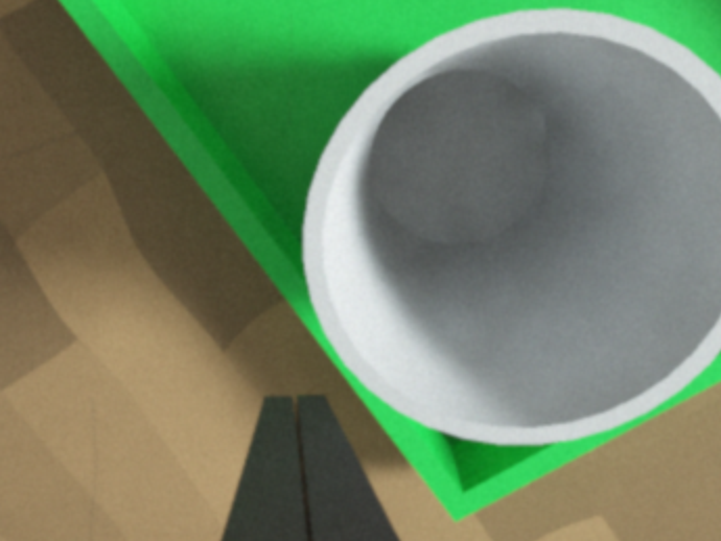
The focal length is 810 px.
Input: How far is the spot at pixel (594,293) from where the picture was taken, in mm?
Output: 162 millimetres
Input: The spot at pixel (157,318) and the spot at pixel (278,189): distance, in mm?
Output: 50 millimetres
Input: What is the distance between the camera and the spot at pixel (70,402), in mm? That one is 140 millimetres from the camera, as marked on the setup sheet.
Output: 140 millimetres
